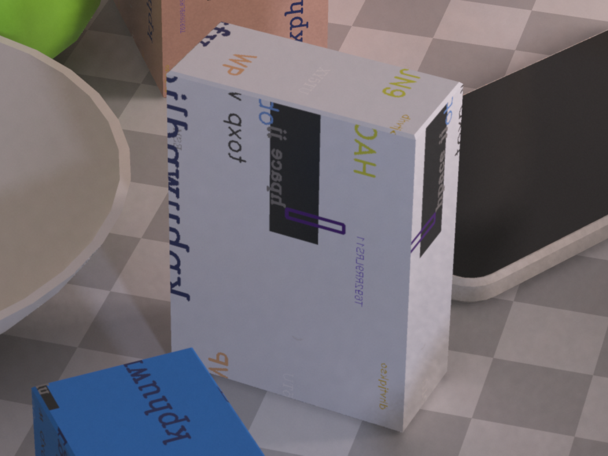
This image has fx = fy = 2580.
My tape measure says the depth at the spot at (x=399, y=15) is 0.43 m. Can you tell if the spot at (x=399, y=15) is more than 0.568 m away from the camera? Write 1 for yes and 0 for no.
0
